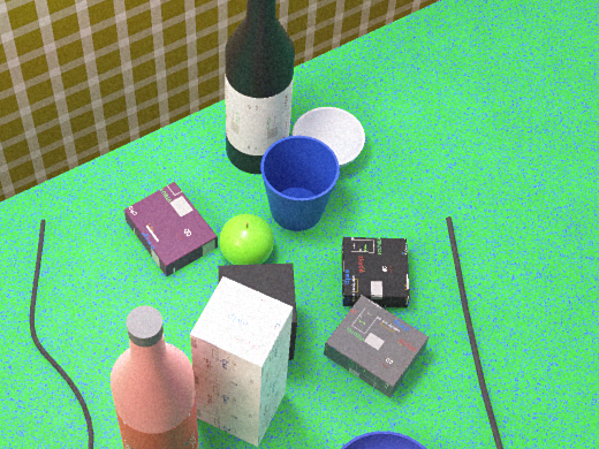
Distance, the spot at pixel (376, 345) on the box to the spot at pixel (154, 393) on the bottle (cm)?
31.6 centimetres
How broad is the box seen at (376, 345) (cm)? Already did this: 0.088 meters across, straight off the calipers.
8.8 centimetres
